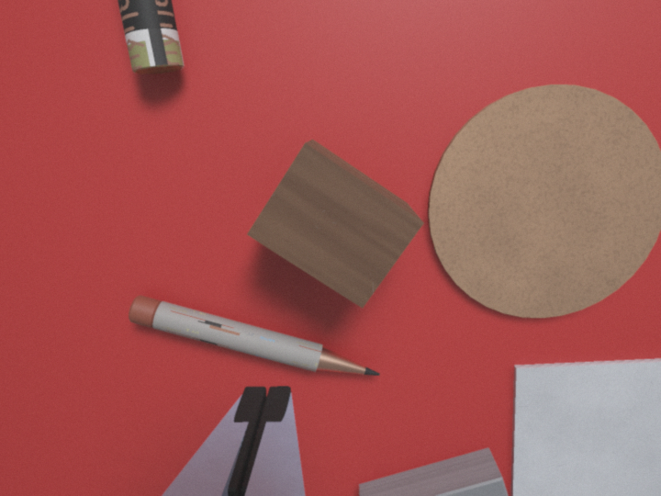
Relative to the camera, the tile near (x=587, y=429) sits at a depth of 8.7 inches.
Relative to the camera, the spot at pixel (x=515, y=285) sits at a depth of 8.1 inches.
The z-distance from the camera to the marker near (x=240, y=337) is 8.1 inches.
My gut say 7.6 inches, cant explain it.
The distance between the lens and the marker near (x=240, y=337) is 8.1 inches.
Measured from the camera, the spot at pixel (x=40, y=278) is 8.4 inches away.
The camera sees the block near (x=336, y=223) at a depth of 6.4 inches.
